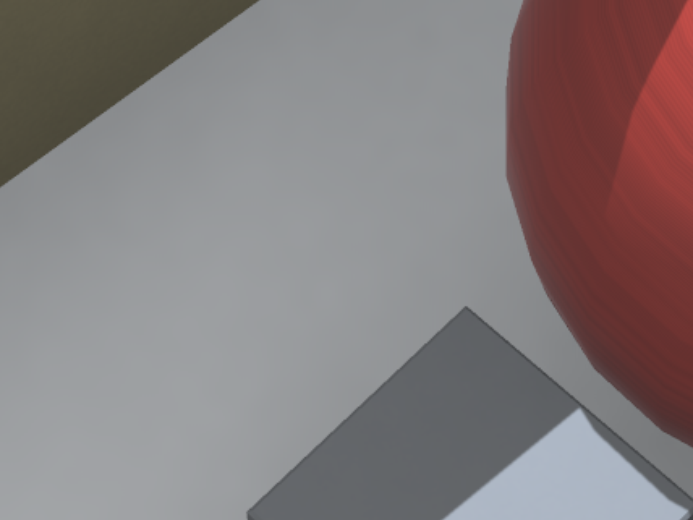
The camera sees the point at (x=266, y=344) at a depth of 26.4cm.
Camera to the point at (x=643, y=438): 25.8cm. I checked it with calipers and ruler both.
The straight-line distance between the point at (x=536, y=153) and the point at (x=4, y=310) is 7.3cm.
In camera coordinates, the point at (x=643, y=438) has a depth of 25.8cm.
